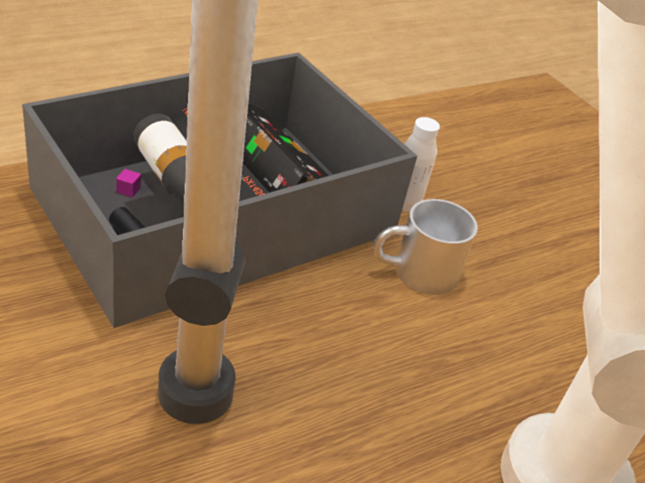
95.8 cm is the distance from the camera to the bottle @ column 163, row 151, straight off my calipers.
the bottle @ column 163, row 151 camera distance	95.8 cm
